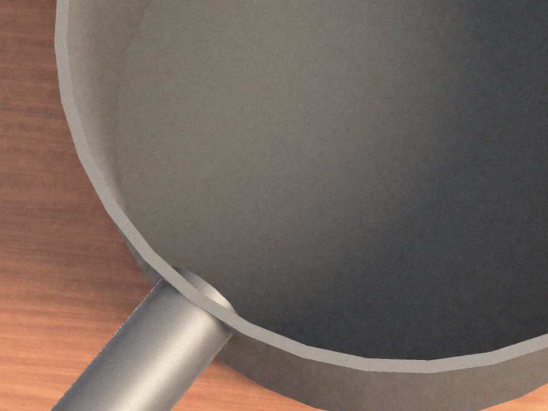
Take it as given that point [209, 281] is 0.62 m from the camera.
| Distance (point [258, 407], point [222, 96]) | 0.088 m |
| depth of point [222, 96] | 0.632 m |
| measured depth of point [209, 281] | 0.62 m |
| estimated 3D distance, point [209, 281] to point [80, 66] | 0.085 m |
